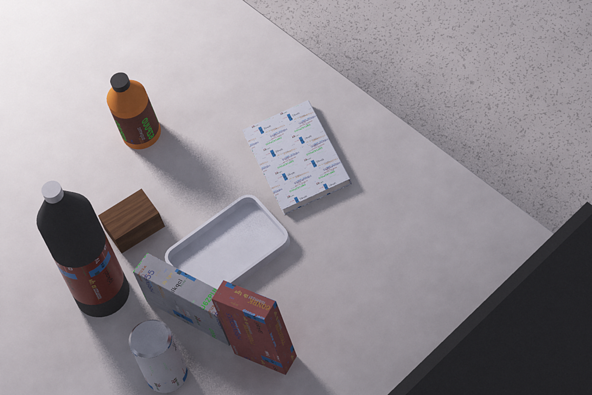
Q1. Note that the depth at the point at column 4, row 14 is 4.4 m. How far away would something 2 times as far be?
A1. 8.8 m

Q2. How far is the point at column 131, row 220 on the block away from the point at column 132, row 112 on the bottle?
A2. 0.18 m

